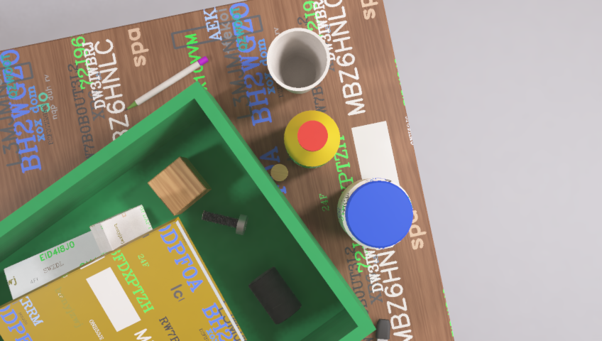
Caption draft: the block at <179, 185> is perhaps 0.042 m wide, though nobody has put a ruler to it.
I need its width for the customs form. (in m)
0.049 m
